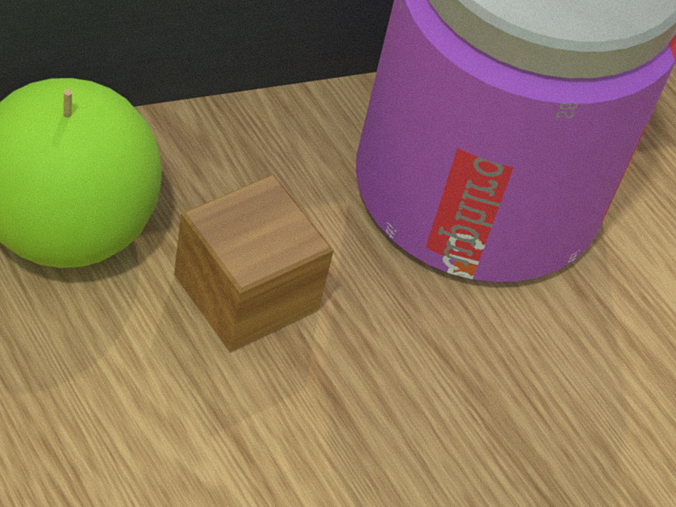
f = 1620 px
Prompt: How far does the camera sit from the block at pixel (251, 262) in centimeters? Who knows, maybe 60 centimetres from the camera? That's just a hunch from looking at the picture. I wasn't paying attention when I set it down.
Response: Approx. 49.3 centimetres

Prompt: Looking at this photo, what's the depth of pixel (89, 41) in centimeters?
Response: Approx. 53.6 centimetres

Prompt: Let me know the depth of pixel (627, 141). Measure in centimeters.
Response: Approx. 50 centimetres

